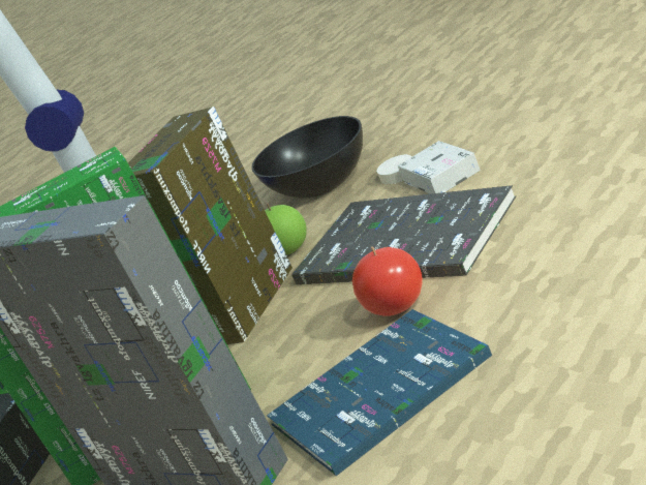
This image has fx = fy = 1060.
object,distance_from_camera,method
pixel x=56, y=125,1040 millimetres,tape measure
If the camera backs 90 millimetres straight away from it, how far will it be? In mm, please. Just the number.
1130
